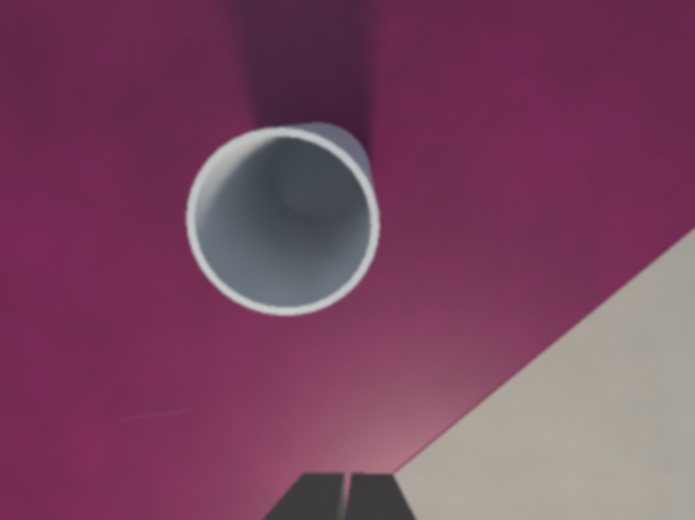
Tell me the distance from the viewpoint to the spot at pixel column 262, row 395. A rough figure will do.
about 0.48 m
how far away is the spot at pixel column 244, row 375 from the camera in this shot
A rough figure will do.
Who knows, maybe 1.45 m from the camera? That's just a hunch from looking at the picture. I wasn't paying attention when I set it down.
about 0.48 m
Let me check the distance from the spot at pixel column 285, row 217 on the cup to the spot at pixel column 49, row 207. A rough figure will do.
about 0.13 m
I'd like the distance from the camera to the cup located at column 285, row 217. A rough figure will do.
about 0.43 m
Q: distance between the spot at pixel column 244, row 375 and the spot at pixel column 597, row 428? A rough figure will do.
about 0.8 m
